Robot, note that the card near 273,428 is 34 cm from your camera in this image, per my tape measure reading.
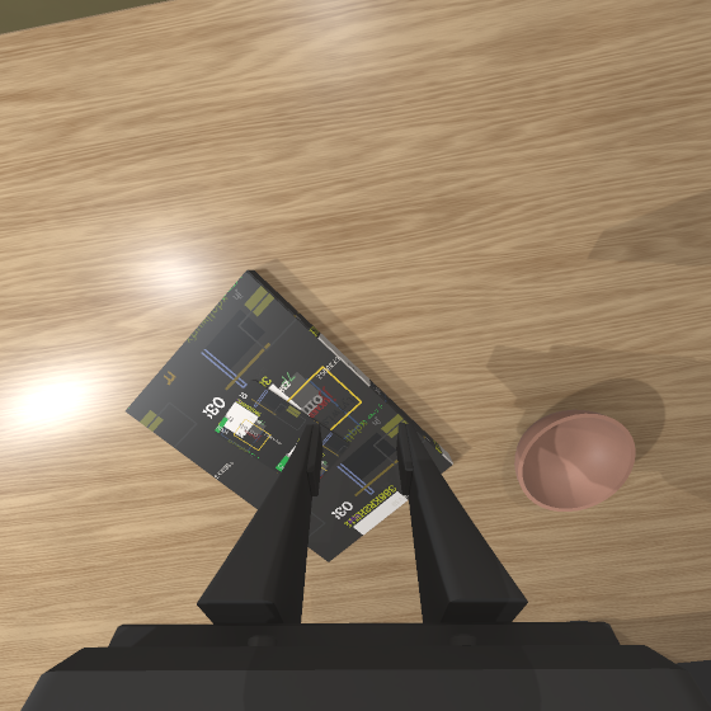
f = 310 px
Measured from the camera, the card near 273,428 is 34 cm away.
